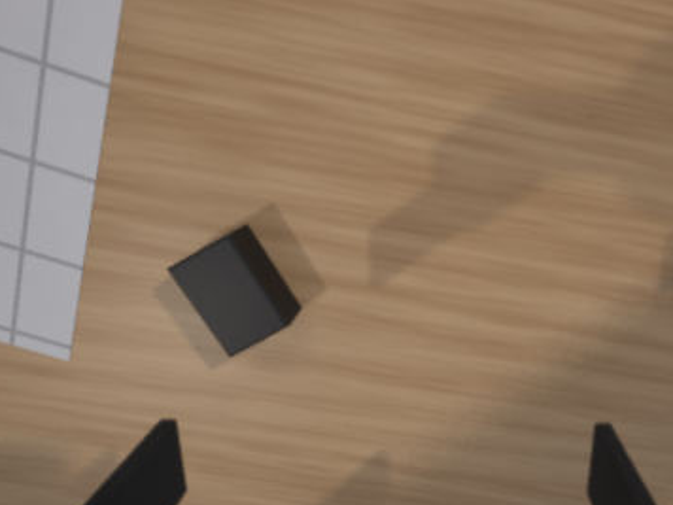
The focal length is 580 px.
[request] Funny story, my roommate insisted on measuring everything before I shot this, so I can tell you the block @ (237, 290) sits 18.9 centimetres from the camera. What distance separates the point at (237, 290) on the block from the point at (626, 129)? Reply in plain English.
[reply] It comes to 13.3 centimetres.
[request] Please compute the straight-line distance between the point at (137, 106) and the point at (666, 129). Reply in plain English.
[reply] Straight line: 16.8 centimetres.
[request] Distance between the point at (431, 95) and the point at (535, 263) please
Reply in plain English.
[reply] Straight line: 6.5 centimetres.
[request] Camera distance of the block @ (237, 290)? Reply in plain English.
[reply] Depth: 18.9 centimetres.
